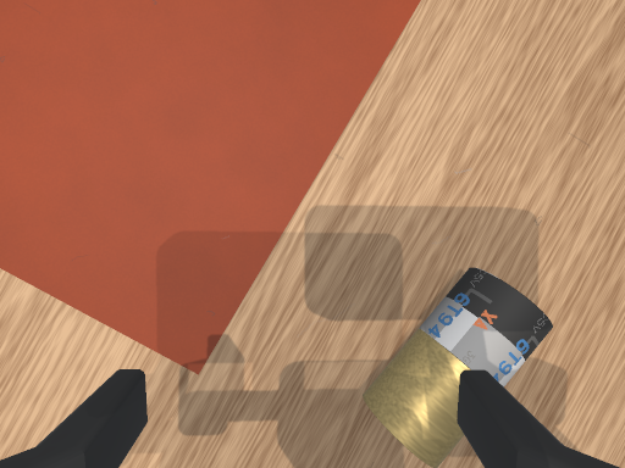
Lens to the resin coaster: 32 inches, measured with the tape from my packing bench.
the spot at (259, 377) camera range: 6.2 inches
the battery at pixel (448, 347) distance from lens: 5.3 inches
